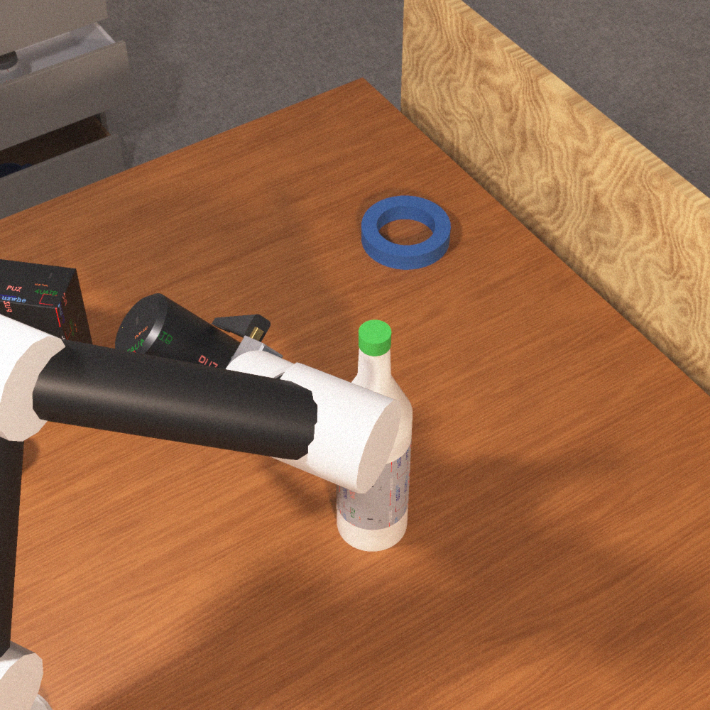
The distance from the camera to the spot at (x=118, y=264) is 169.1 cm.
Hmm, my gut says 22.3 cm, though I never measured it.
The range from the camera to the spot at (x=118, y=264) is 169.1 cm.
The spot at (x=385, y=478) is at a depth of 130.5 cm.
